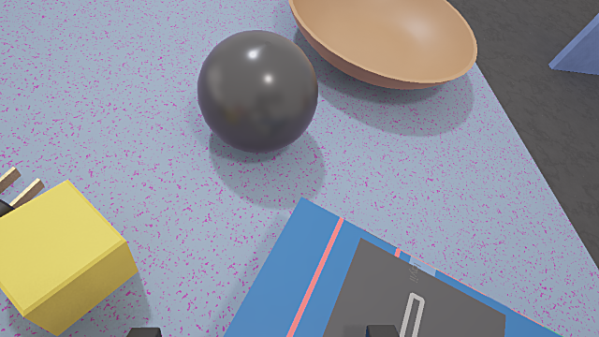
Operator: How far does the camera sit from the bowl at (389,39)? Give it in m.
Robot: 0.32
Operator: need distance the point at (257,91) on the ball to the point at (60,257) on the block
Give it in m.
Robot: 0.1
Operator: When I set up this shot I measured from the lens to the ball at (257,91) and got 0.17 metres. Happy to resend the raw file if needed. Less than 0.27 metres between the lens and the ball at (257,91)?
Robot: Yep
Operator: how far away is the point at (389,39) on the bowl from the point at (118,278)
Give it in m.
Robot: 0.28
